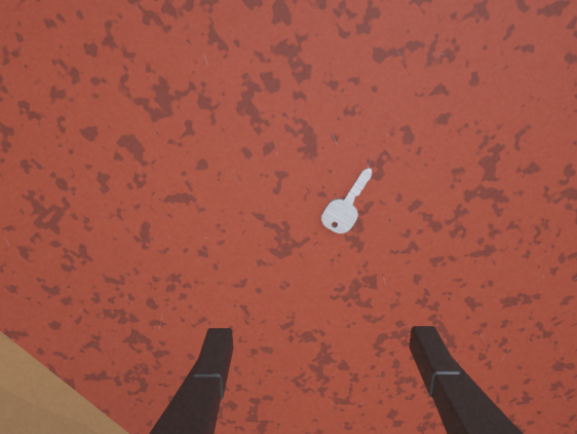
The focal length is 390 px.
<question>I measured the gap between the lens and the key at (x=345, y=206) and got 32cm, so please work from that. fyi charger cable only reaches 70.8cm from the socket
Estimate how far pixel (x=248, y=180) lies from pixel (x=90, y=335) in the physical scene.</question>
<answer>21.8cm</answer>
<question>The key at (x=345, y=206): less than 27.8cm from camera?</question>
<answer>no</answer>
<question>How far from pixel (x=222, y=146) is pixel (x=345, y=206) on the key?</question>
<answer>11cm</answer>
